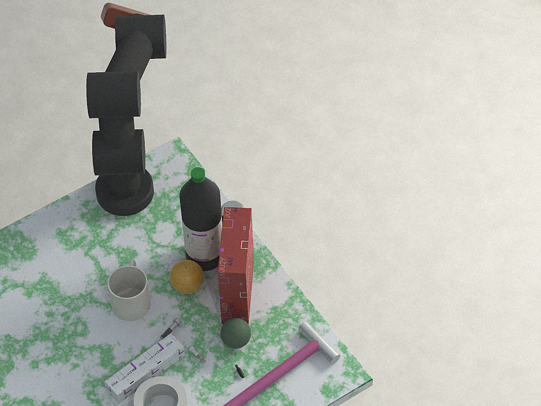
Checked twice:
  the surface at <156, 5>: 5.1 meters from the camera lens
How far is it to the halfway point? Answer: 2.55 meters
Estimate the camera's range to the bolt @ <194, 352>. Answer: 3.62 meters
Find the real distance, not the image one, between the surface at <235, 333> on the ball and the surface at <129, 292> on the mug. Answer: 0.29 meters
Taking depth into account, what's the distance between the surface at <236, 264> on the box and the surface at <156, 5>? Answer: 1.78 meters
